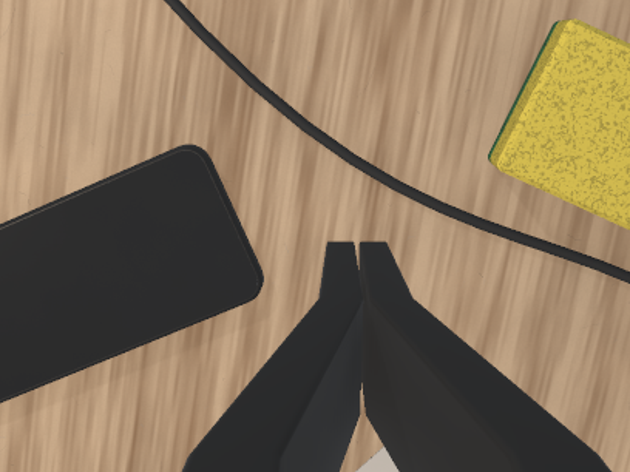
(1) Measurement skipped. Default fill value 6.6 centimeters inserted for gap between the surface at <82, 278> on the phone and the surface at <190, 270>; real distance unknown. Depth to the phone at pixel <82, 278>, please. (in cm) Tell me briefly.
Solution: About 35.6 cm.
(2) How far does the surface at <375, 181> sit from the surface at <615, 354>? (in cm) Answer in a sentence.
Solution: The distance is about 13.1 cm.
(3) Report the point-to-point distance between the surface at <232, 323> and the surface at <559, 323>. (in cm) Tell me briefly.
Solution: Roughly 14.4 cm in a straight line.
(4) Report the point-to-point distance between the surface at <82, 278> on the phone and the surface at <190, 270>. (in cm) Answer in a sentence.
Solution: It comes to 4.8 cm.
